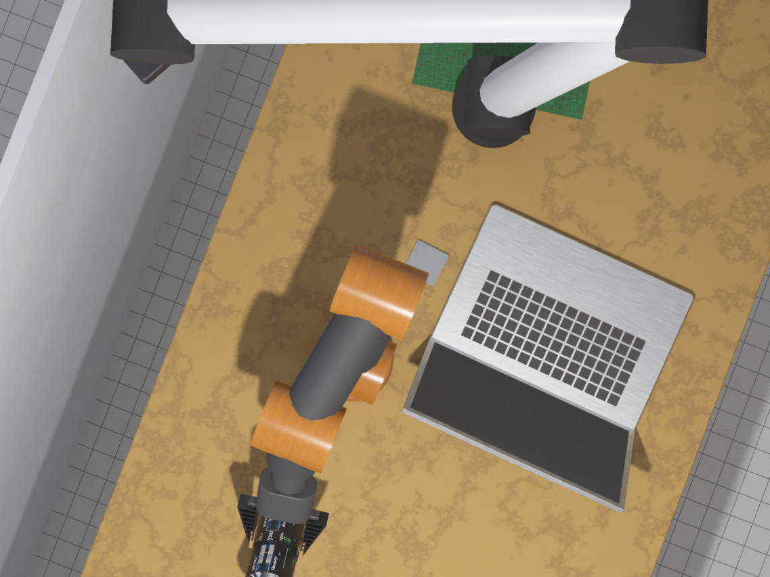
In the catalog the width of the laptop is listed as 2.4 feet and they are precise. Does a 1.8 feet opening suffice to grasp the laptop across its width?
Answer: No.
